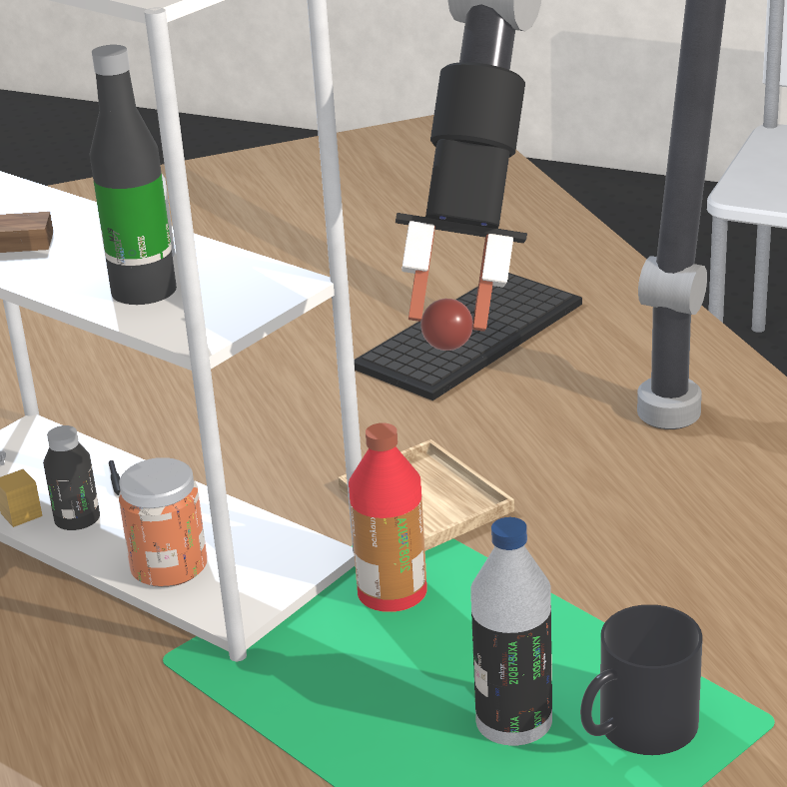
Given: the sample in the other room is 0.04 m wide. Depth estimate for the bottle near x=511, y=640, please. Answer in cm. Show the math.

Physical size ~ 6.7 cm
Opposite edges: (473, 632), (551, 631)
Size in the image = sqrt((551 - 473)**2 + (632 - 631)**2) = 78 px
Focal length ~ 1740 px
Distance from the camera = focal length * physical size / size in the image = 1740 * 6.7 / 78 = 149.5 cm
